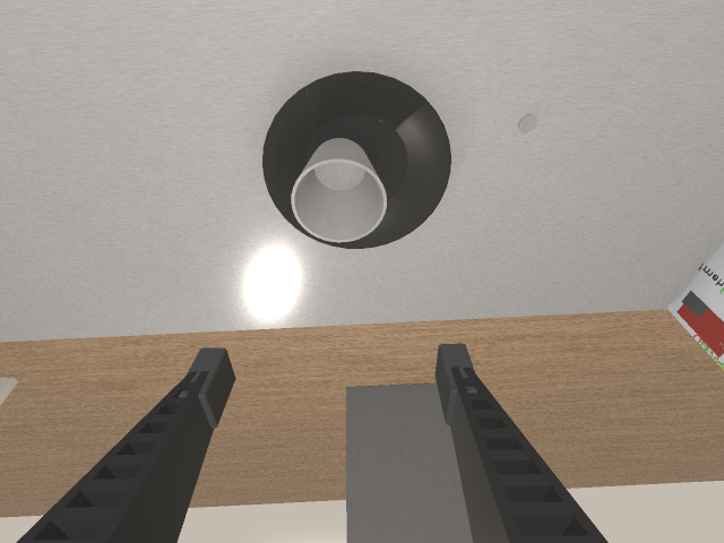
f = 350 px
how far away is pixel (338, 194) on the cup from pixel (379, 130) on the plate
Around 8 cm.
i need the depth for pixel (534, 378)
About 245 cm.
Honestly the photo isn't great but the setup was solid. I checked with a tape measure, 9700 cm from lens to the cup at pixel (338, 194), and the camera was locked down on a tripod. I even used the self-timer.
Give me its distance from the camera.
That 9700 cm doesn't fit this picture. I'd estimate 40 cm.
